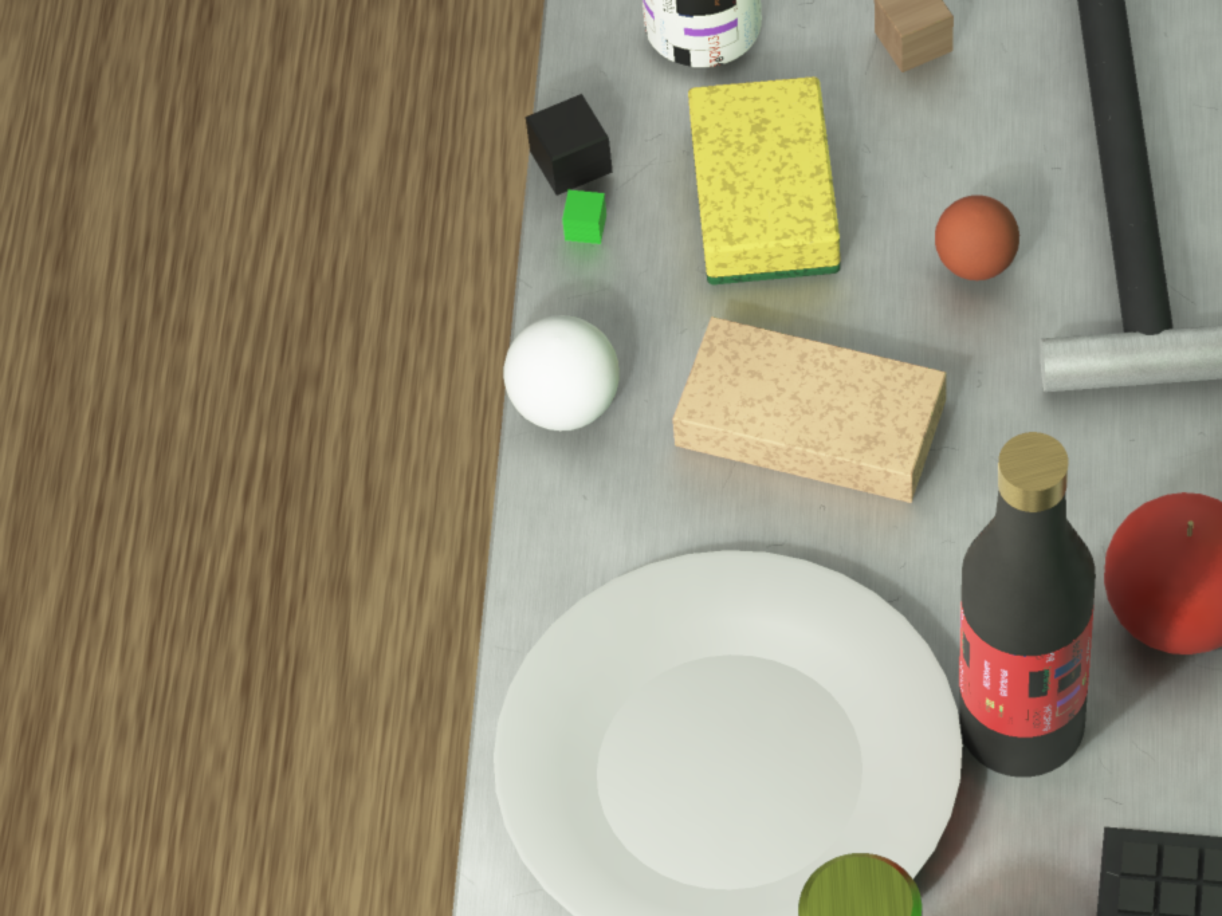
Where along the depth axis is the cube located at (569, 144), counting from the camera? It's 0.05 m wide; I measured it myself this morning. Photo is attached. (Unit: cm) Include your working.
True size = 5.0 cm (from the question)
Opposite edges: (534, 158), (602, 130)
Size in pixels = √((602 - 534)² + (158 - 130)²) = 74 px
Focal length ≈ 4070 px
Depth = focal length · true size / size in pixels = 4070 · 5.0 / 74 = 275.0 cm
